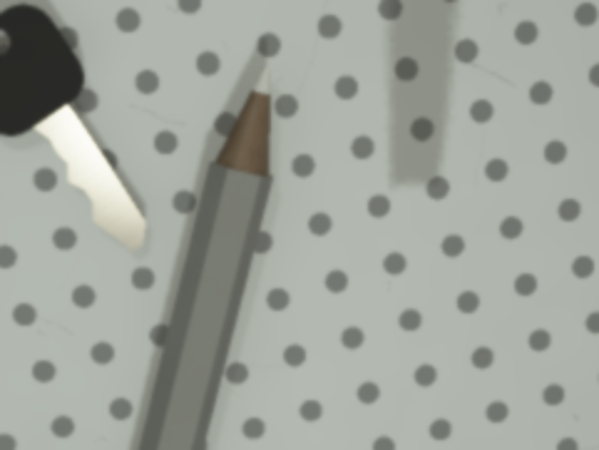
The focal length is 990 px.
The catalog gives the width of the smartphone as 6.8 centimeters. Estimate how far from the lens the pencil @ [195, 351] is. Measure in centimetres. 16.2cm
